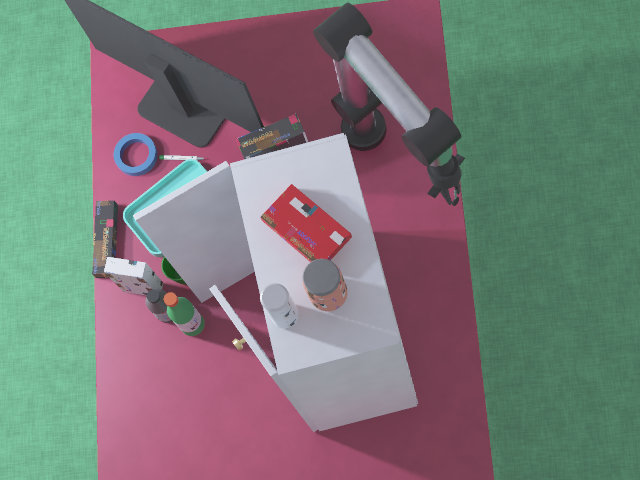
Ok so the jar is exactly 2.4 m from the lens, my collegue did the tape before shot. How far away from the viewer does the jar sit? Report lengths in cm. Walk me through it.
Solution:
Distance: about 240.0 cm (from the question)
So the depth is 240.0 cm.
